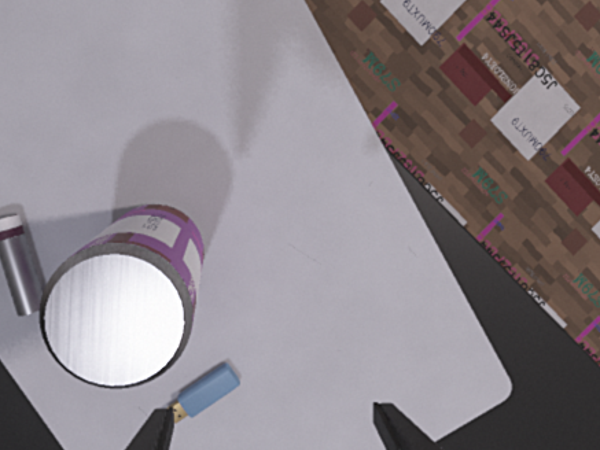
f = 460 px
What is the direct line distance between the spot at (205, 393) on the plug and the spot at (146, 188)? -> 5.8 in
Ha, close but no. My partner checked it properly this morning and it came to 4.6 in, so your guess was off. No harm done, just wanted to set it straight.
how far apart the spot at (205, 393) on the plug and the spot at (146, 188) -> 4.6 in
